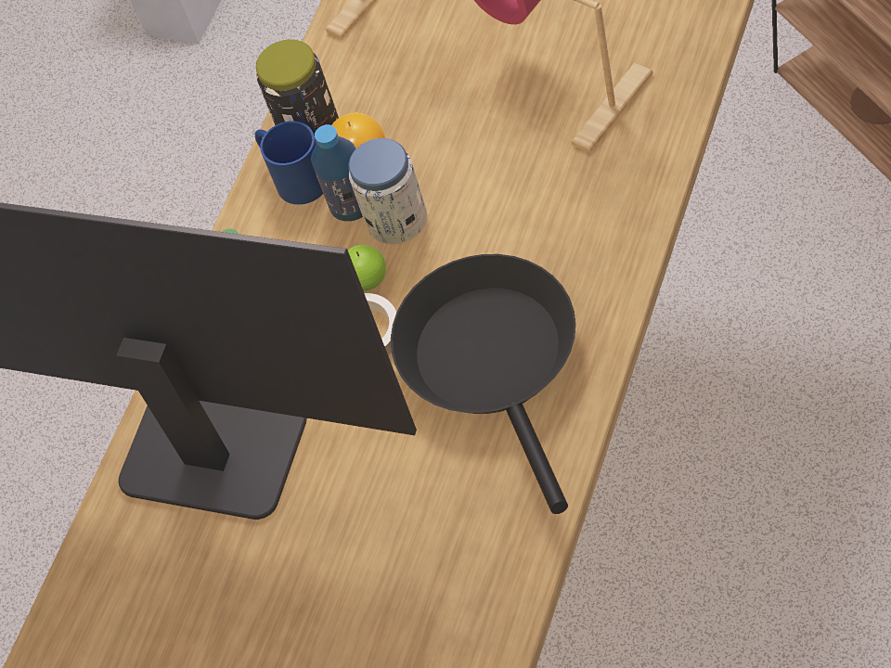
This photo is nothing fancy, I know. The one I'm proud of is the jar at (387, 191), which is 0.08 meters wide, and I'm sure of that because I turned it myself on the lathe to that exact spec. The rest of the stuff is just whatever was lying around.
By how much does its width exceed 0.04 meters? 0.04 meters
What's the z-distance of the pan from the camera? about 2.26 meters
